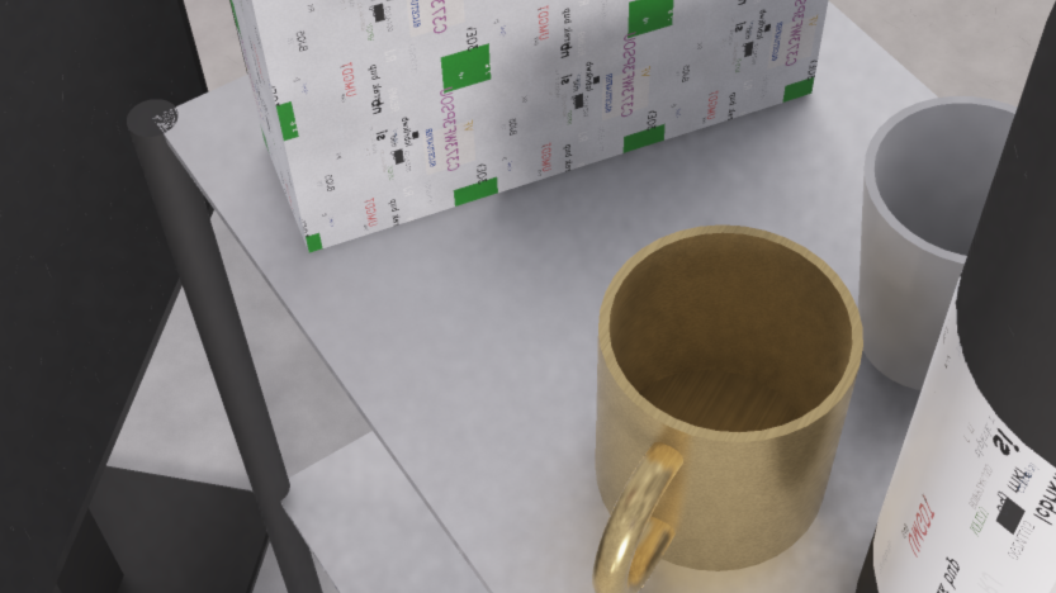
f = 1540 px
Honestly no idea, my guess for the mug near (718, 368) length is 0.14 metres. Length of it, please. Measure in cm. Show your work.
Depth ~ 45.9 cm
Edges: (725, 569), (733, 226)
Apparent span = sqrt((733 - 725)**2 + (569 - 226)**2) = 343 px
Real span = depth * apparent span / focal length = 45.9 * 343 / 1540 = 10.2 cm
